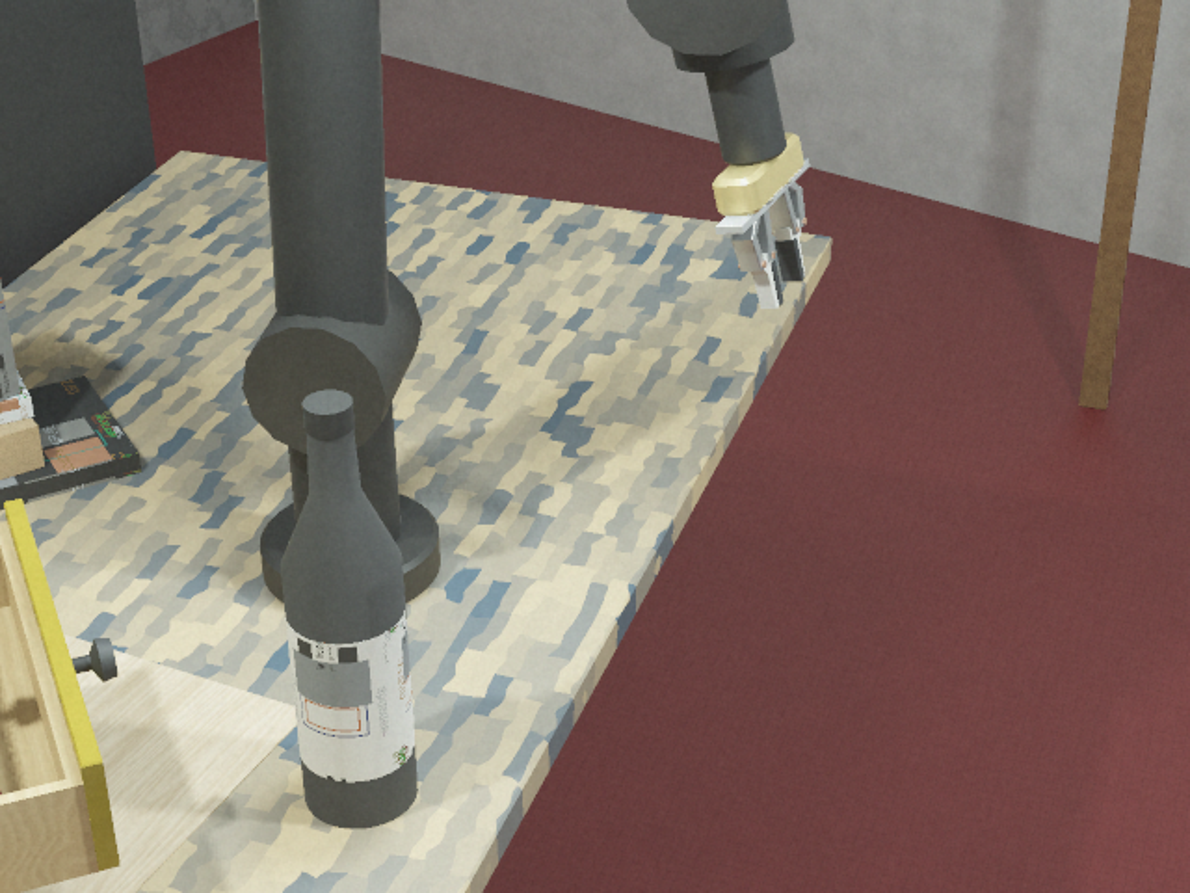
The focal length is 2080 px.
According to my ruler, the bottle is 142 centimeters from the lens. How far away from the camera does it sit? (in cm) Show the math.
Distance = 142.0 cm (given)
There's nothing to calculate: the depth is 142.0 cm.
